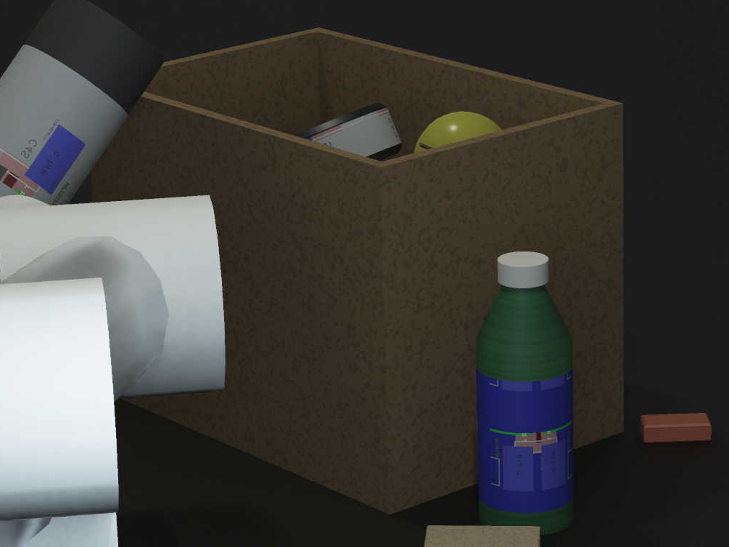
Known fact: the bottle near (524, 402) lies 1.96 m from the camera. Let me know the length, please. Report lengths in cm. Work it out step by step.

Distance from the camera = 196.0 cm (as stated)
Endpoints: (522, 251), (526, 525)
Size in pixels = sqrt((526 - 522)^2 + (525 - 251)^2) = 274 px
Focal length ≈ 2970 px
Physical size = distance from the camera * size in pixels / focal length = 196.0 * 274 / 2970 = 18.1 cm
